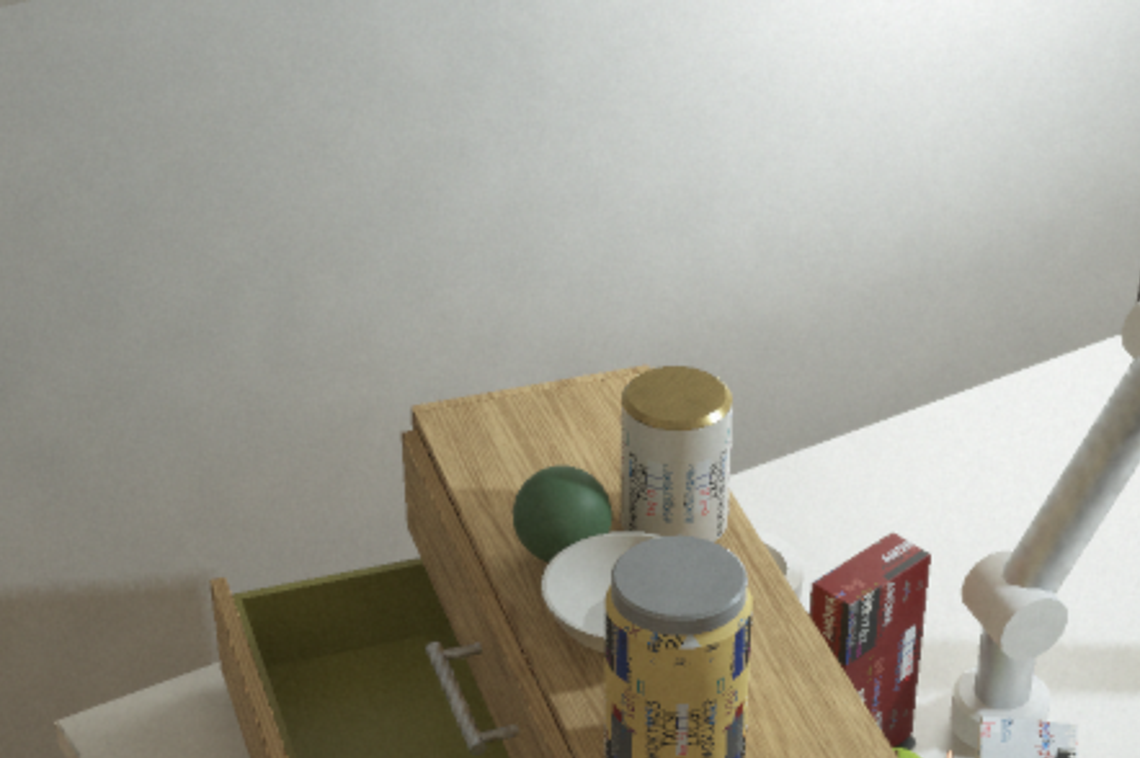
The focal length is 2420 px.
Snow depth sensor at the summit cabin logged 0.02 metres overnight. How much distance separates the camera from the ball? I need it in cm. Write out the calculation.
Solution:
Actual size ≈ 6.3 cm
Endpoints: (517, 529), (602, 487)
Size in pixels = sqrt((602 - 517)^2 + (529 - 487)^2) = 95 px
Depth = focal length * actual size / size in pixels = 2420 * 6.3 / 95 = 160.5 cm
